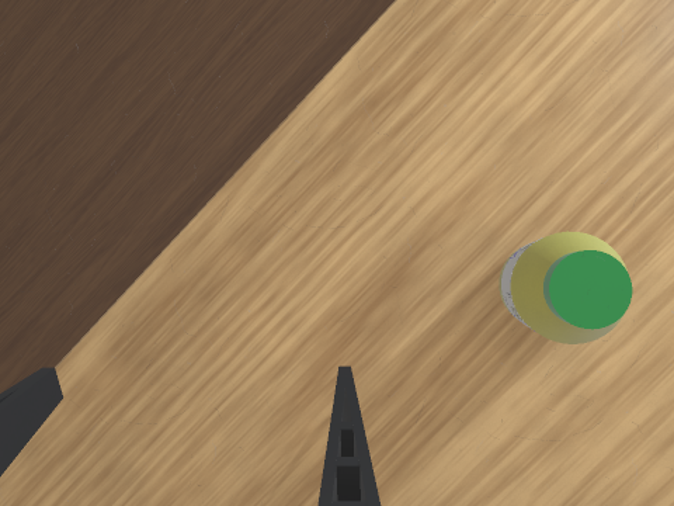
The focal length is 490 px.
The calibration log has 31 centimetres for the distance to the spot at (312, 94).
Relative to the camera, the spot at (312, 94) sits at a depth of 31 centimetres.
